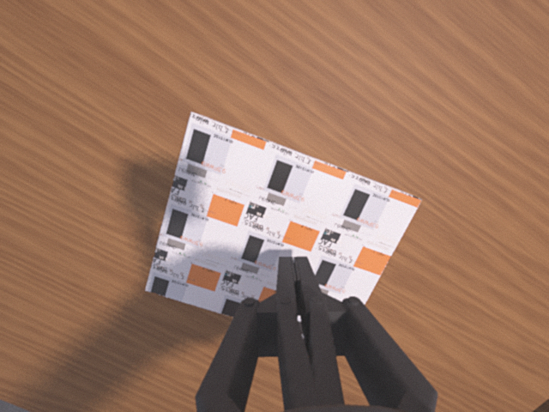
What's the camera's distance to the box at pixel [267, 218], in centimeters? I'd say 16.6 cm.
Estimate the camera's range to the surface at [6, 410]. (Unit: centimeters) 125.8 cm from the camera.
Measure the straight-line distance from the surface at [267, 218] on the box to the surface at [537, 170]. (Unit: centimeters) Somewhere around 20.5 cm.
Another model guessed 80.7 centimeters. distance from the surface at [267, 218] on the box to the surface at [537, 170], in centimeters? Roughly 20.5 cm in a straight line.
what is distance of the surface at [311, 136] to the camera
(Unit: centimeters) 17.6 cm from the camera.
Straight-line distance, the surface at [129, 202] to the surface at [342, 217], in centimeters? I get 16.1 cm.
